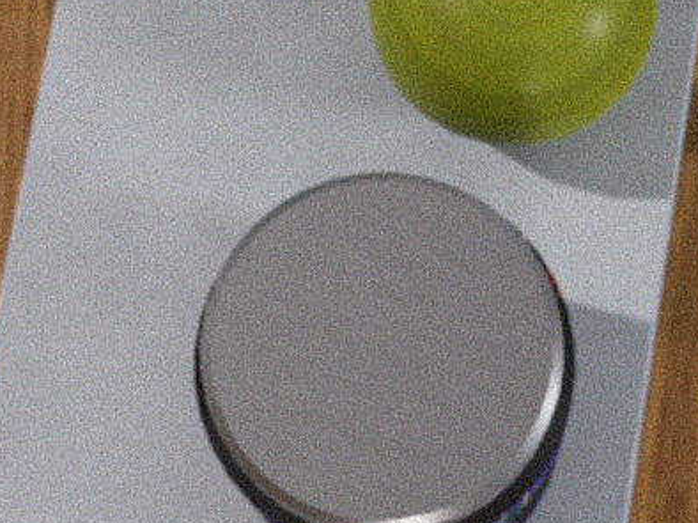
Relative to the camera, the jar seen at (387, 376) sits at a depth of 20.4 in.
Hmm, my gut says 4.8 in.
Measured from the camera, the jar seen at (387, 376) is 20.4 in away.
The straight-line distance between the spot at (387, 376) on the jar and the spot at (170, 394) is 4.9 in.
